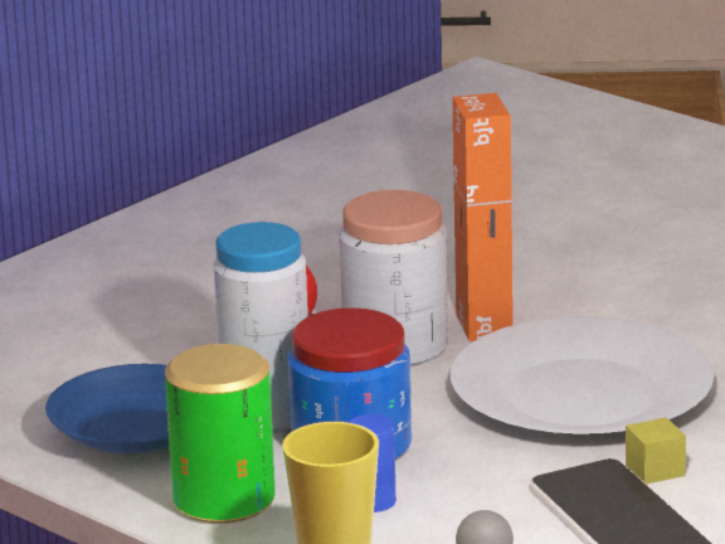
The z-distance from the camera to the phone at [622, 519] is 2.18 meters.
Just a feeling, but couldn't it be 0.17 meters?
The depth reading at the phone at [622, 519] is 2.18 meters.
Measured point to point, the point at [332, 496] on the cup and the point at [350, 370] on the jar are 0.18 meters apart.
